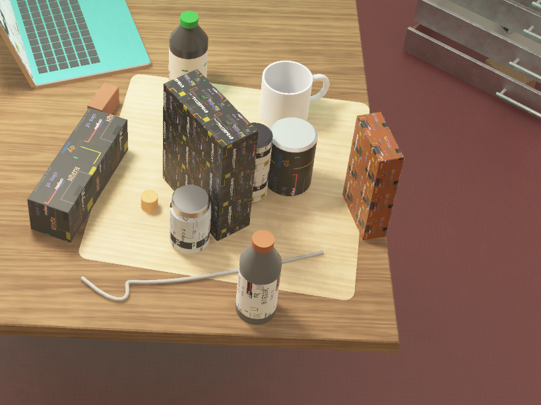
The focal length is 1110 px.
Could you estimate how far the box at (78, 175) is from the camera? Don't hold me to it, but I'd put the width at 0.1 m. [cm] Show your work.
Actual size: about 9.2 cm
Edge pixels: (54, 159), (103, 189)
Apparent size = sqrt((103 - 54)^2 + (189 - 159)^2) = 57 px
Distance = focal length * actual size / apparent size = 1110 * 9.2 / 57 = 179.2 cm
